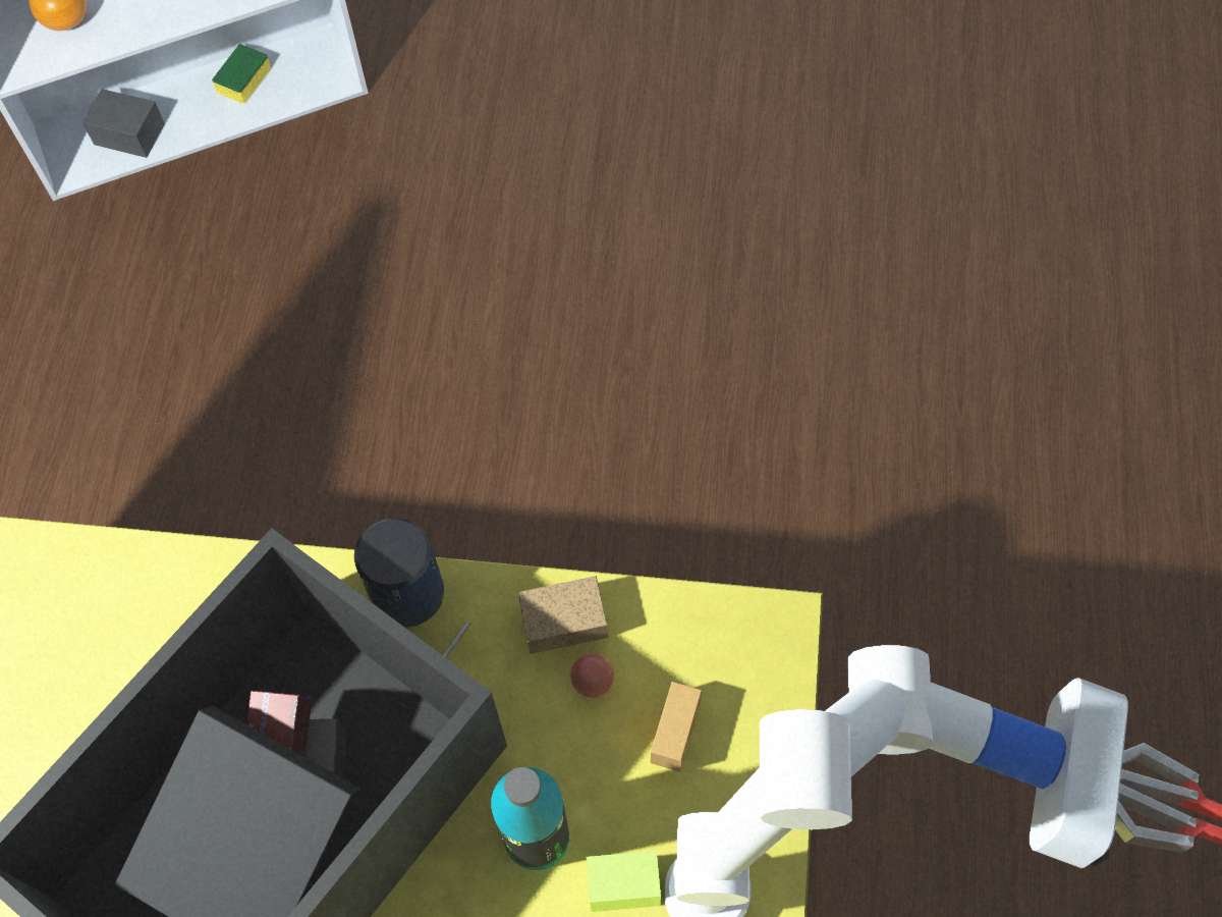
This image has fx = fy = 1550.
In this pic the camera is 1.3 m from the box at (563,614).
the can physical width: 0.06 m.
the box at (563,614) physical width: 0.07 m.
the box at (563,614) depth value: 1.3 m.
